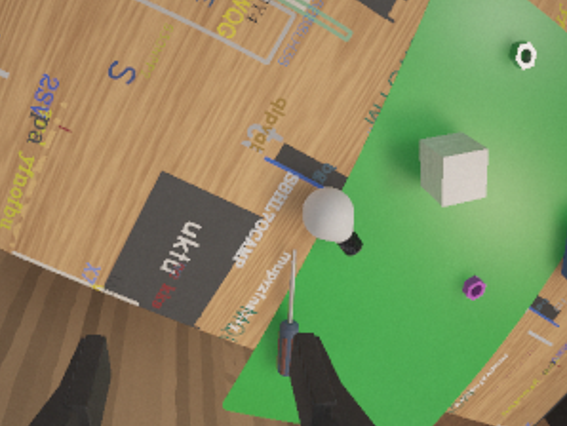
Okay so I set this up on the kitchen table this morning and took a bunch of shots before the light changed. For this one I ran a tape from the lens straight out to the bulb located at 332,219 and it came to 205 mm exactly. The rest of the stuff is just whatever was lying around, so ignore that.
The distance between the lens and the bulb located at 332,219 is 205 mm.
